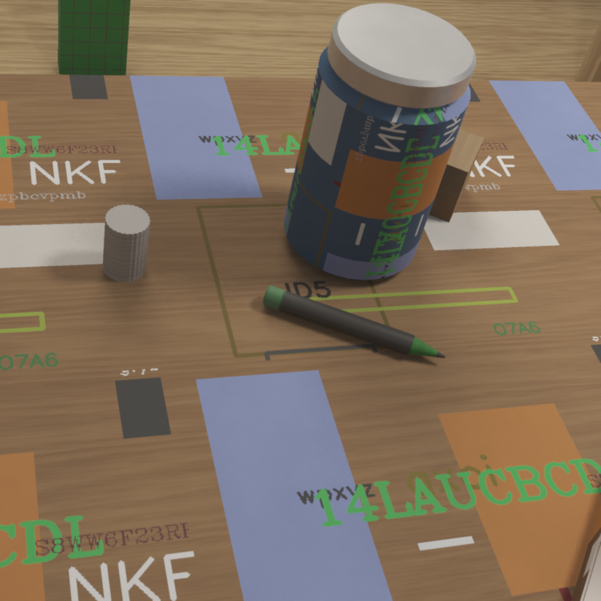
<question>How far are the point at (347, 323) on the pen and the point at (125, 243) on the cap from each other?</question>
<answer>Somewhere around 11.2 cm.</answer>
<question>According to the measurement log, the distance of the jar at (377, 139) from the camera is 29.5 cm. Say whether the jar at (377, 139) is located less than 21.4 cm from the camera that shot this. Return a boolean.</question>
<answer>false</answer>
